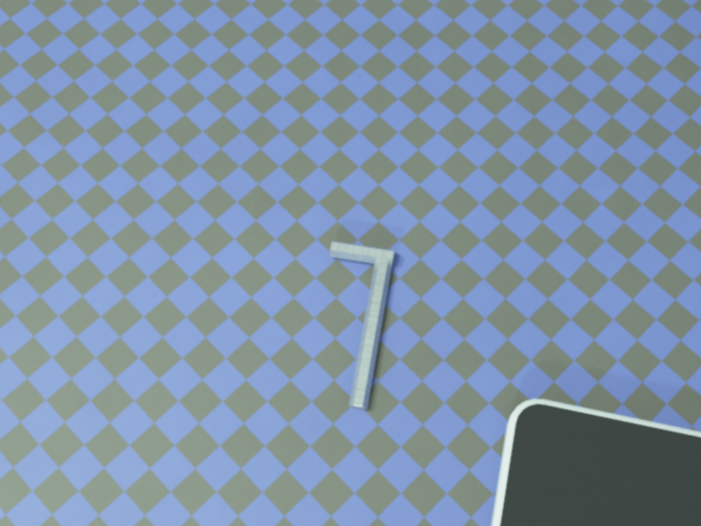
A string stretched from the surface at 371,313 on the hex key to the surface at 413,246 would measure 3.4 cm.
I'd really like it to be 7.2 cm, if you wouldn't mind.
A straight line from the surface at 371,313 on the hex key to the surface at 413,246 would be 3.4 cm long.
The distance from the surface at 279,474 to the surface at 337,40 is 18.2 cm.
